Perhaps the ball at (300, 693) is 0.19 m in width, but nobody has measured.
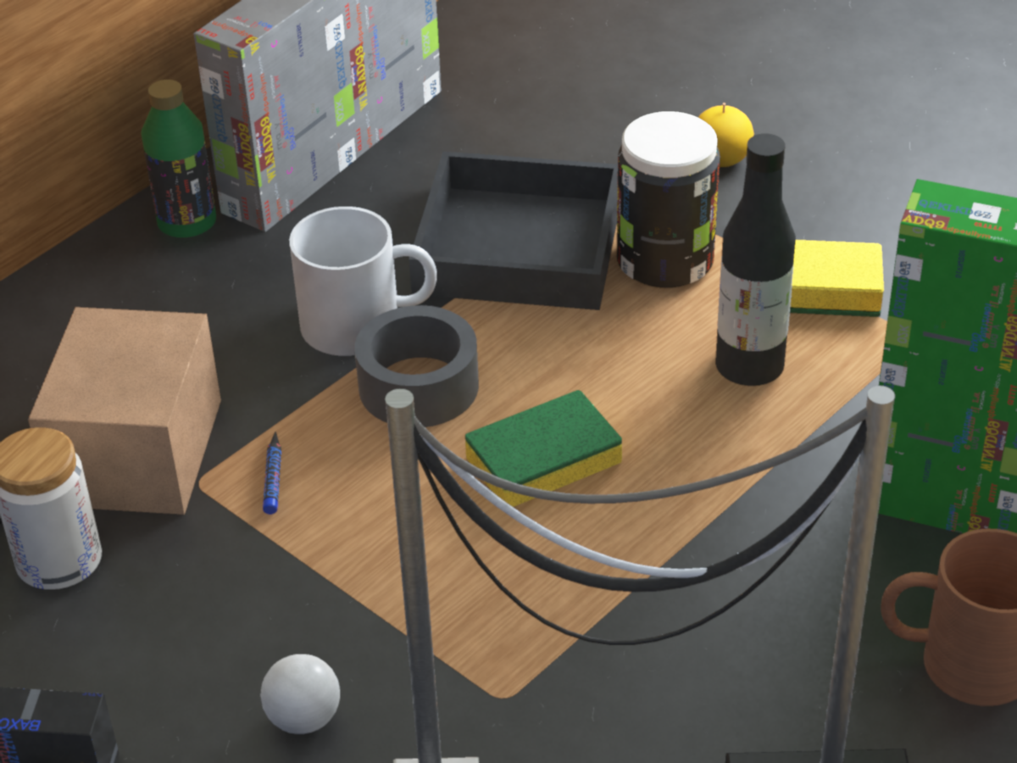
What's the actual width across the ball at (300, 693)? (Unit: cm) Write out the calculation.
Distance ≈ 142.0 cm
Endpoints: (261, 694), (339, 694)
Size in the image = 339 - 261 = 78 px
Focal length ≈ 1990 px
Real size = distance * size in the image / focal length = 142.0 * 78 / 1990 = 5.6 cm
